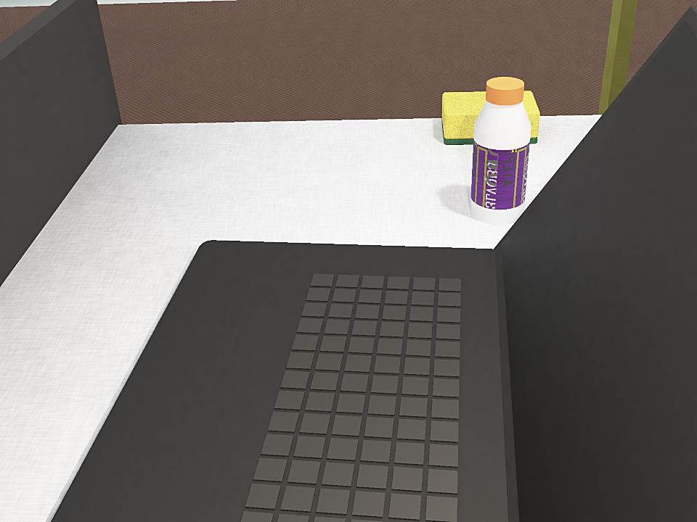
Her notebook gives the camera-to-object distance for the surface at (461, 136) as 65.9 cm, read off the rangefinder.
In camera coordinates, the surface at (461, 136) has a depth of 65.9 cm.
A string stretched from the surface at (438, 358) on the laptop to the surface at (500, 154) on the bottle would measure 16.7 cm.
